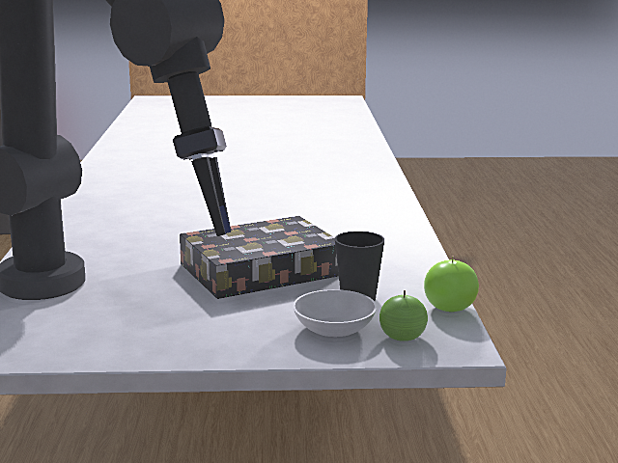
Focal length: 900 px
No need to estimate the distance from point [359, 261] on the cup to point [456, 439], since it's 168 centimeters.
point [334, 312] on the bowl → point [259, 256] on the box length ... 18 centimeters.
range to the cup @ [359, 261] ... 143 centimeters.
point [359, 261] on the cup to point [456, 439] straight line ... 168 centimeters.
